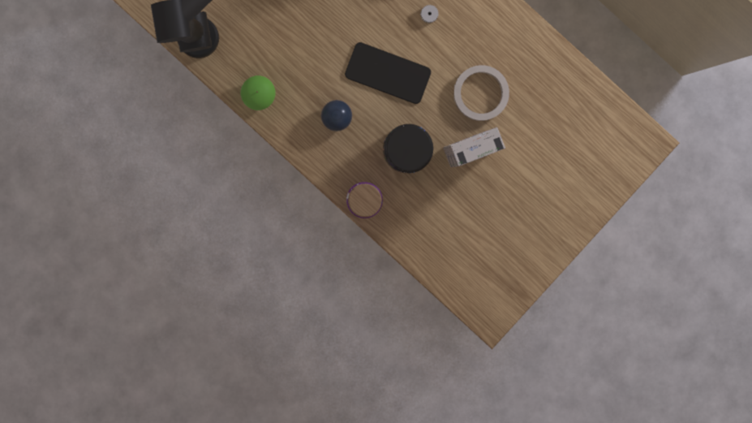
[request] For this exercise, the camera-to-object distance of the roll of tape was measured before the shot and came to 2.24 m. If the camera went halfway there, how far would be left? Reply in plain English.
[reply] It works out to 1.12 m.
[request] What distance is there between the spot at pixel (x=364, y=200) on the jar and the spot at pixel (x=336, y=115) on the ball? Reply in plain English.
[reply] 0.13 m
